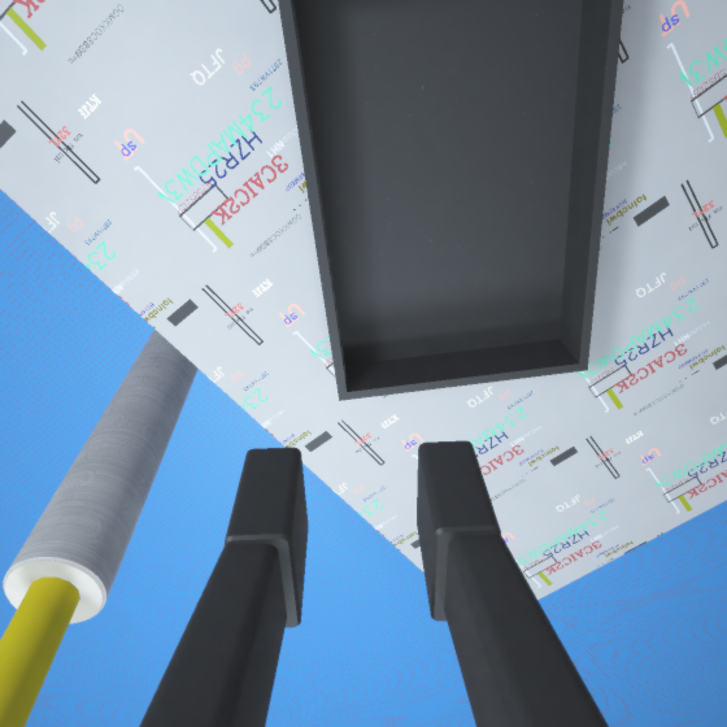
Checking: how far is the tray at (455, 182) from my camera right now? Its depth is about 38.2 centimetres.
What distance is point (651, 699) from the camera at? Around 224 centimetres.
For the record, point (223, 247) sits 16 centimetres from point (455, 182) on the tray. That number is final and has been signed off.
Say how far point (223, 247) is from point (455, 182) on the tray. 16 centimetres, going by the figure you gave.
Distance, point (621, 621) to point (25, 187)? It comes to 216.5 centimetres.
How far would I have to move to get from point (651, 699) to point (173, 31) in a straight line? Straight line: 266.4 centimetres.
